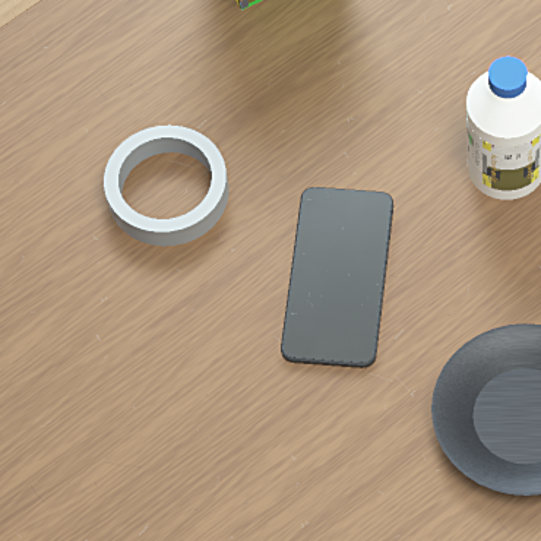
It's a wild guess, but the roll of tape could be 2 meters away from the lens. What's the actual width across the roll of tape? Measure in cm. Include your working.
Depth: about 200.6 cm
Opposite edges: (107, 197), (225, 173)
Apparent size = sqrt((225 - 107)^2 + (197 - 173)^2) = 120 px
Focal length: about 2490 px
Physical size = depth * apparent size / focal length = 200.6 * 120 / 2490 = 9.7 cm
